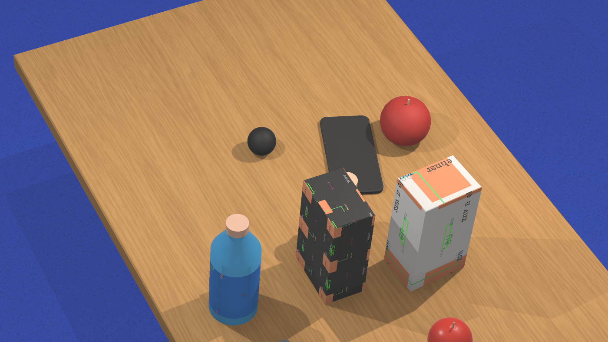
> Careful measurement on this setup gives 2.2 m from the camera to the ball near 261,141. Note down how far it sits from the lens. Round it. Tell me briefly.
From what you told me, 2.2 m.
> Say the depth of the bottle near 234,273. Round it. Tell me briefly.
That's 1.9 m.
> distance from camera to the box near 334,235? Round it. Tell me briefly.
1.9 m.
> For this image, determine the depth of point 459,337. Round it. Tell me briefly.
It's 2 m away.
